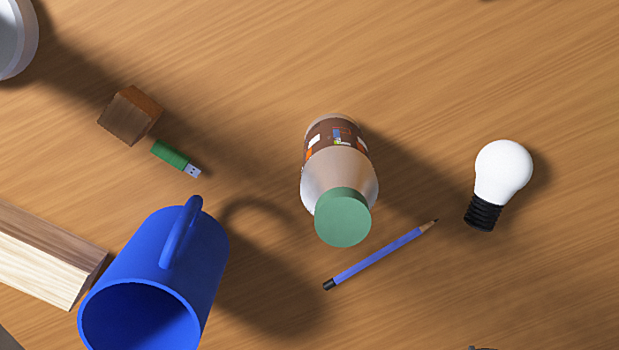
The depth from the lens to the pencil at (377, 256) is 39.4 centimetres.
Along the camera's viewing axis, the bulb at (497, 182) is 33.1 centimetres out.
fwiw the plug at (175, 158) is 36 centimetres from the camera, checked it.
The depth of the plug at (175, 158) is 36 centimetres.
